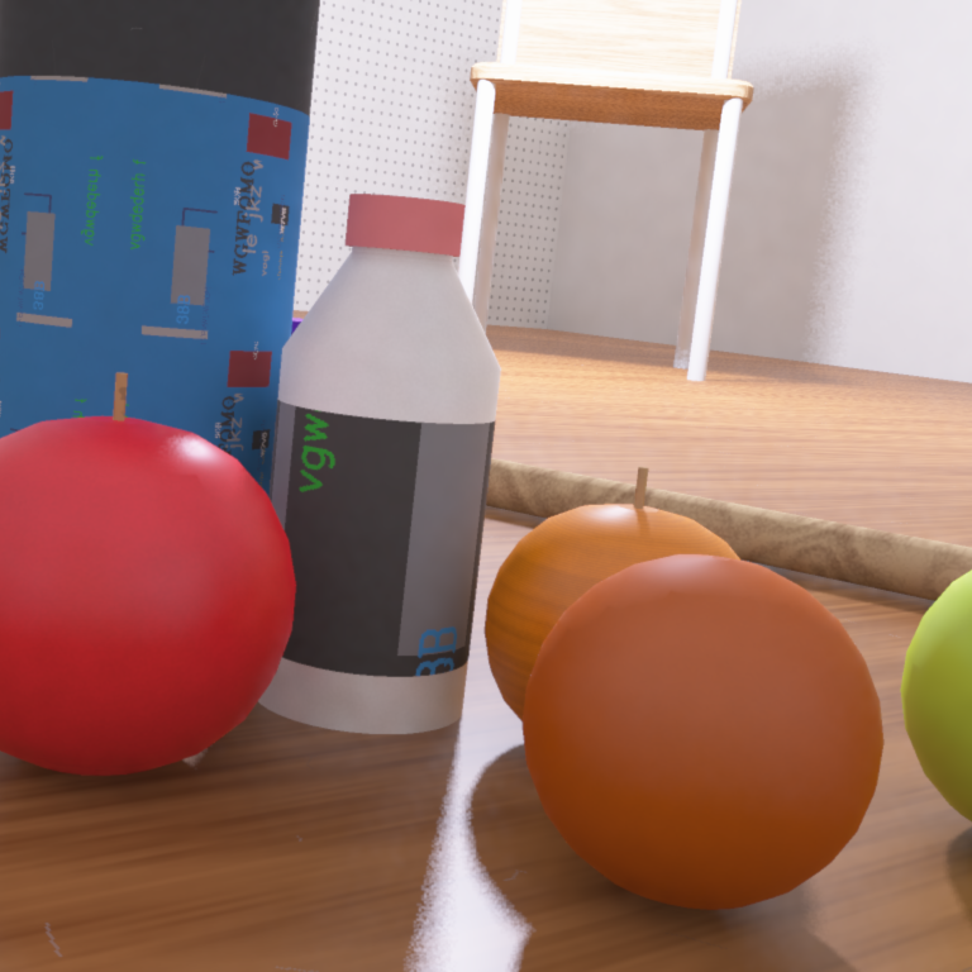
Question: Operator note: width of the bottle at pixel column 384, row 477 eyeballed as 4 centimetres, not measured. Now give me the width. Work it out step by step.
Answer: Depth ≈ 35.2 cm
Endpoints: (274, 453), (489, 475)
Apparent size = √((489 − 274)² + (475 − 453)²) = 216 px
Focal length ≈ 1380 px
Physical size = depth × apparent size ÷ focal length = 35.2 × 216 ÷ 1380 = 5.5 cm
